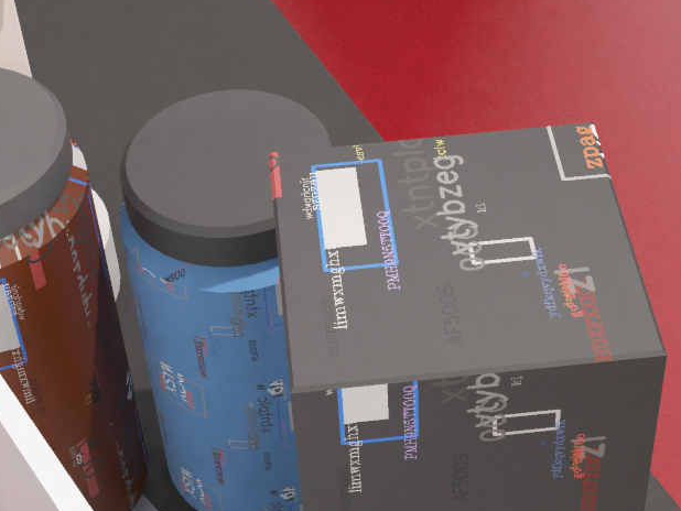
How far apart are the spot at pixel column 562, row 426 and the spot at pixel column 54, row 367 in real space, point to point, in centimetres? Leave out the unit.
18
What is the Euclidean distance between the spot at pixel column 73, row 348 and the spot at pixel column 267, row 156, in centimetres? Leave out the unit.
8
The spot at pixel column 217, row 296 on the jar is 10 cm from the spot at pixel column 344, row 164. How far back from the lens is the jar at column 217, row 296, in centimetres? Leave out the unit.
44
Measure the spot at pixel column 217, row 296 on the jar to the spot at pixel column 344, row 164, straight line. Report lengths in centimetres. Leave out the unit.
10
